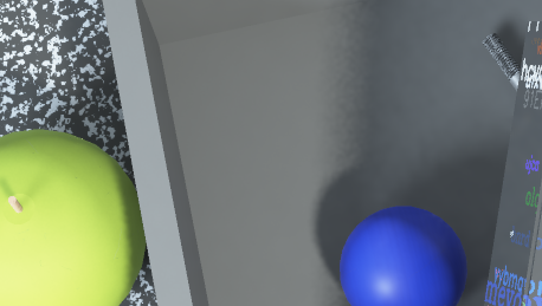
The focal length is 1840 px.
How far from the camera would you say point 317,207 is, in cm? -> About 63 cm.
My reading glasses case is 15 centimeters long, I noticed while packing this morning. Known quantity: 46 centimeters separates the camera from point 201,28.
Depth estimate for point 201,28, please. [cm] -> 46 cm, as you mentioned.
